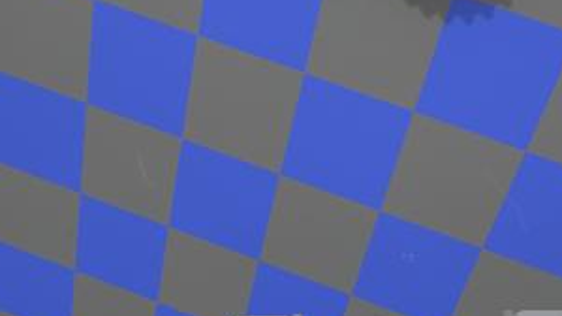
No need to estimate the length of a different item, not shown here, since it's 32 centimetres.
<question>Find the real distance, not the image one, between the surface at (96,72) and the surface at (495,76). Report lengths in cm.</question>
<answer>Approximately 9 centimetres.</answer>
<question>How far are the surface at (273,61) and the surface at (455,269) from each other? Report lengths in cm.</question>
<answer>Approximately 6.2 centimetres.</answer>
